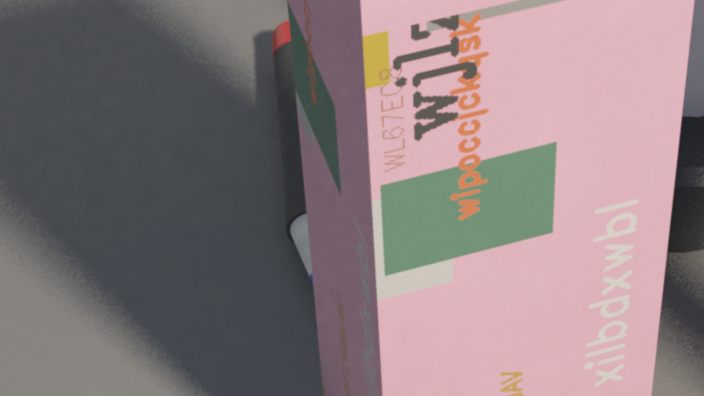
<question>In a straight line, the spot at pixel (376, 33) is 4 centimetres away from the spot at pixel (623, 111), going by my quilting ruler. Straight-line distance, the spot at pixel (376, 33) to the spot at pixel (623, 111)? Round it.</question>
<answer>The spot at pixel (376, 33) and the spot at pixel (623, 111) are 4 centimetres apart.</answer>
